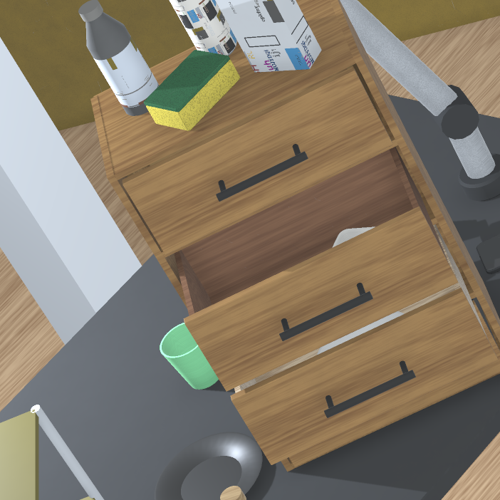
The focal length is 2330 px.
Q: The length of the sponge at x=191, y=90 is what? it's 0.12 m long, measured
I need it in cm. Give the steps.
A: Real span ≈ 12.0 cm (your figure)
So the length is 12.0 cm.
